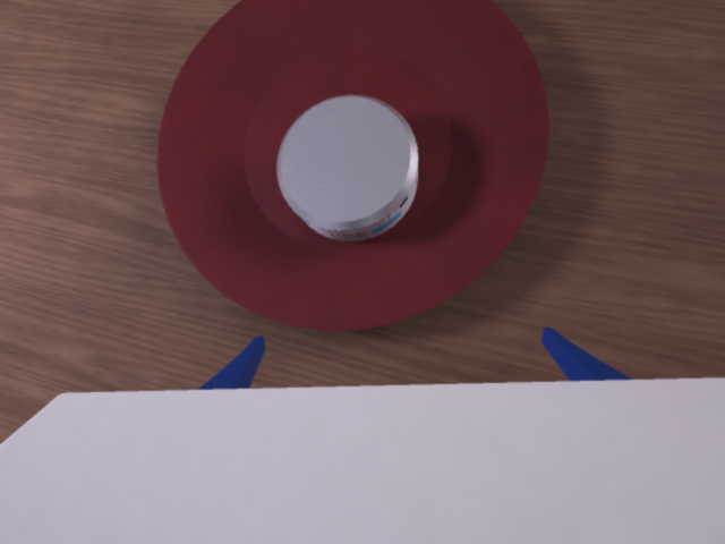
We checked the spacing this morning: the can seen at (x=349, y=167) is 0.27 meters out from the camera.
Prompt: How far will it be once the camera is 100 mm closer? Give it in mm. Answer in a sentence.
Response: That would be 170 mm.

